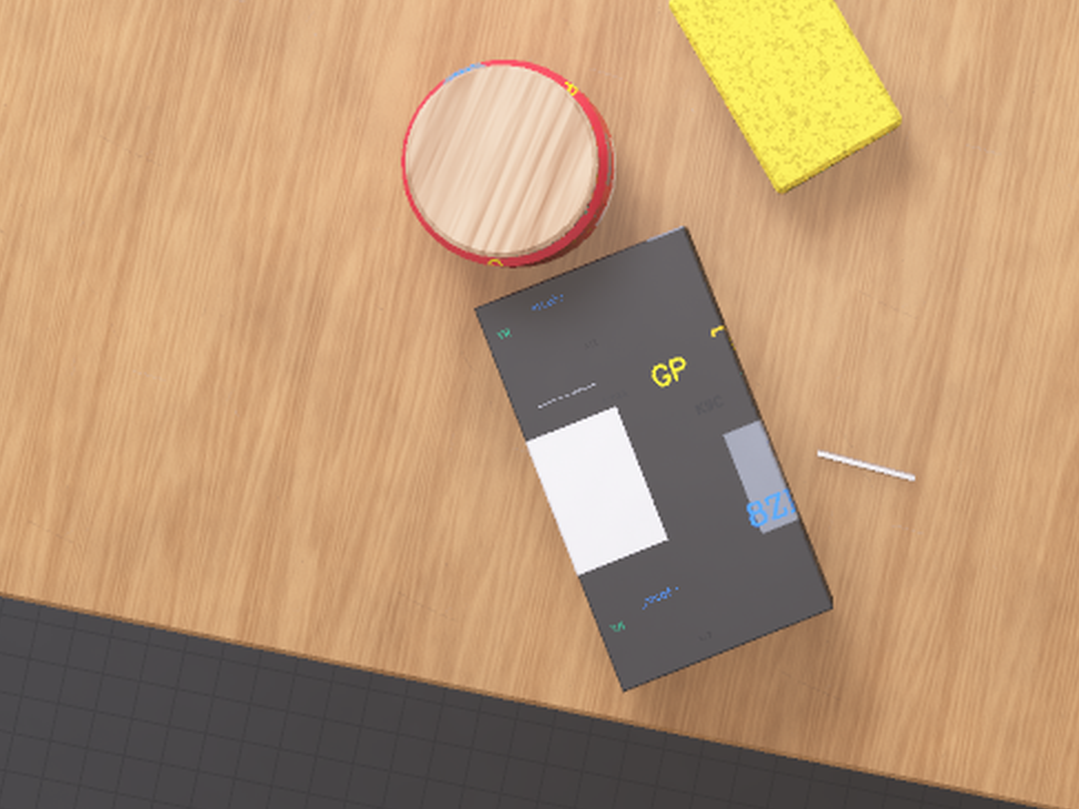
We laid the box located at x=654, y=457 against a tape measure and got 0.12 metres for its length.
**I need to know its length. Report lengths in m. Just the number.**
0.12

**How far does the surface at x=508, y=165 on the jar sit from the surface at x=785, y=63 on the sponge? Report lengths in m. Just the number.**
0.1

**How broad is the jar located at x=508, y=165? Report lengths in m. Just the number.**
0.06

